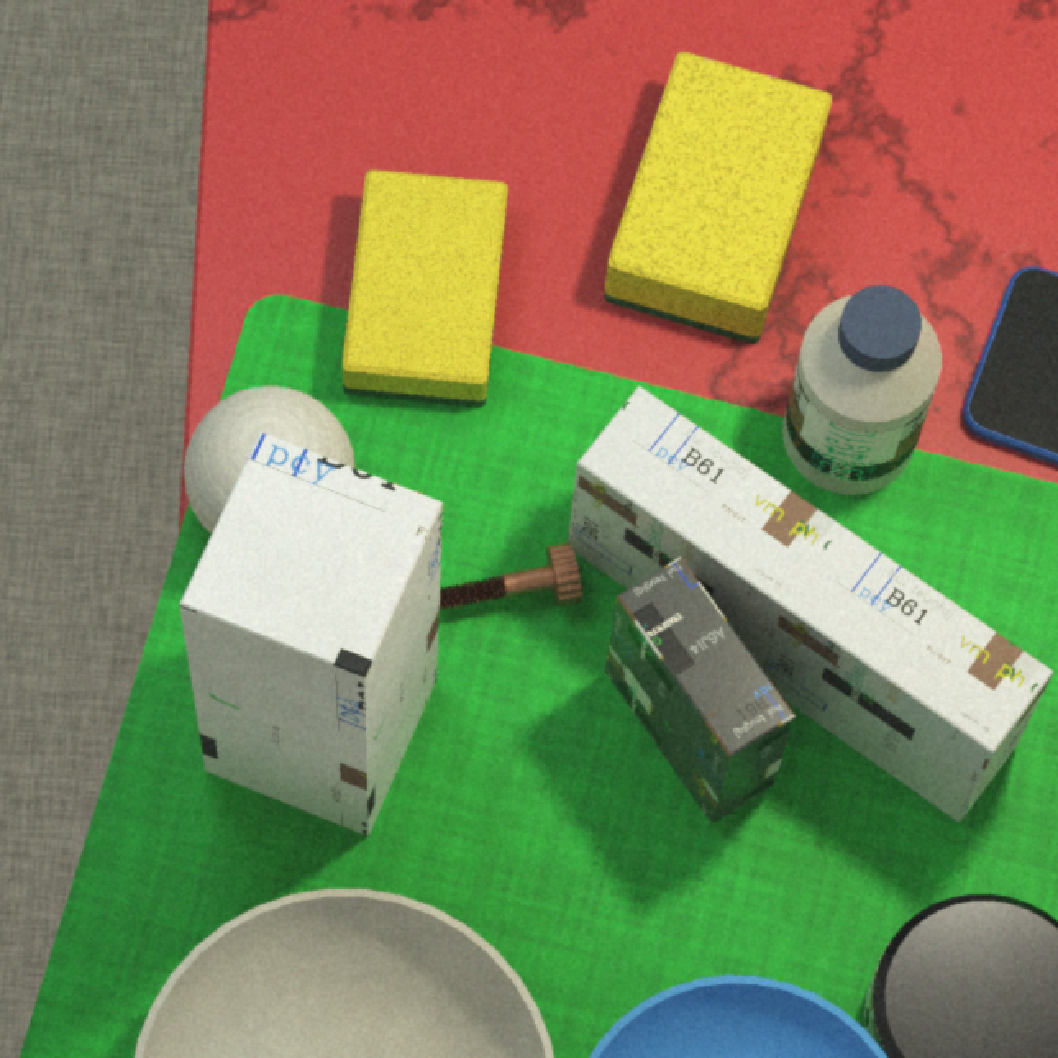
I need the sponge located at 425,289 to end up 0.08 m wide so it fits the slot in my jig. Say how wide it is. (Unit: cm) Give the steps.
Distance ≈ 154.5 cm
Endpoints: (353, 280), (496, 296)
Size in pixels = √((496 − 353)² + (296 − 280)²) = 144 px
Focal length ≈ 3880 px
True size = distance × size in pixels / focal length = 154.5 × 144 / 3880 = 5.7 cm
